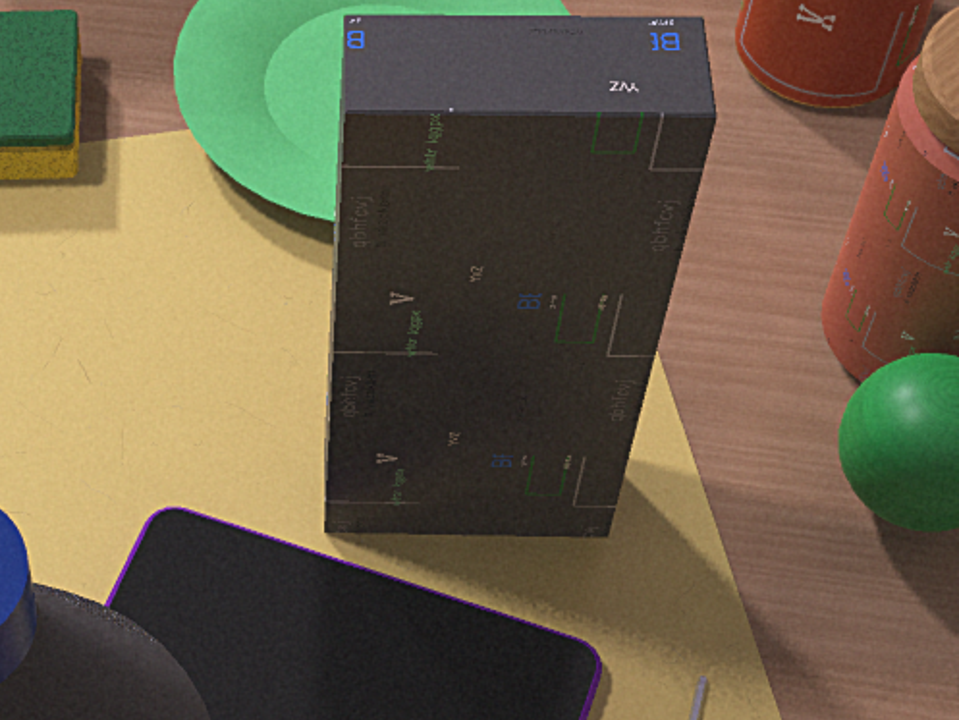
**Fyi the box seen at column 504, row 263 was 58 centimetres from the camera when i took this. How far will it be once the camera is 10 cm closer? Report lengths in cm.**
That comes to 48 cm.

